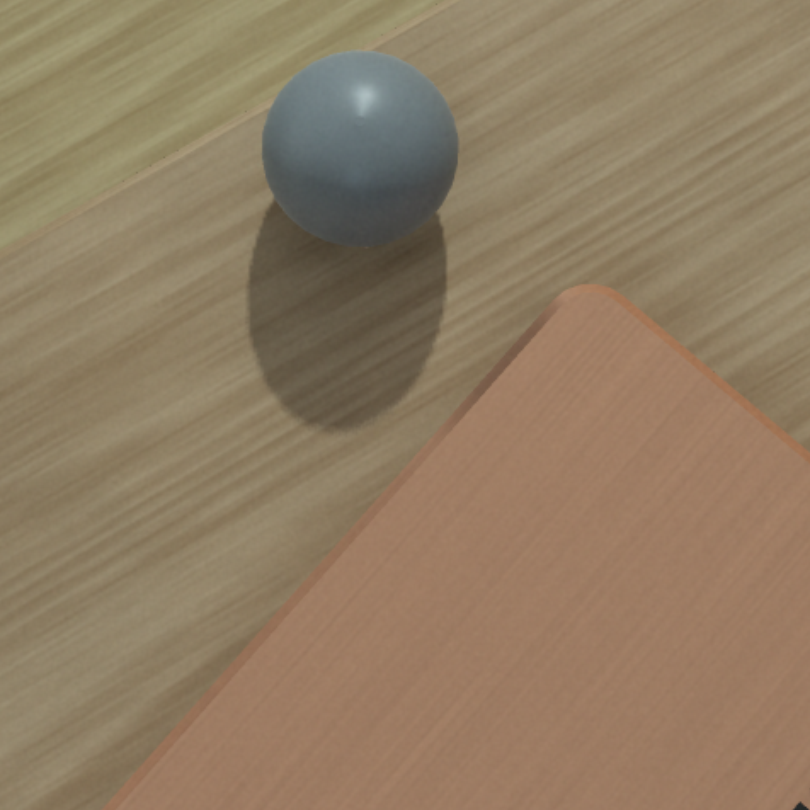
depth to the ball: 22 in
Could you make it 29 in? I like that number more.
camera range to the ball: 22 in
